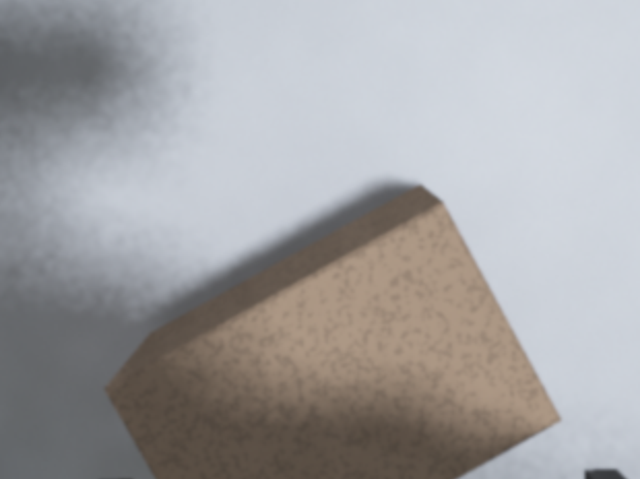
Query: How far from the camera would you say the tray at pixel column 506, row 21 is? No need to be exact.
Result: 8 inches
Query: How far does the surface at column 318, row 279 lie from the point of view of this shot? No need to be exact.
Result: 7 inches
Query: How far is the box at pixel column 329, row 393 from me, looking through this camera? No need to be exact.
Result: 7 inches
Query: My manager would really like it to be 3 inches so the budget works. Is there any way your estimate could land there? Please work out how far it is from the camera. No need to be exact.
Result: 7 inches
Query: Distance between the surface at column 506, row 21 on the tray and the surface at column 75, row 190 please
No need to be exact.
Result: 4 inches
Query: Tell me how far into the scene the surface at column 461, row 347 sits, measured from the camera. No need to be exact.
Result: 7 inches
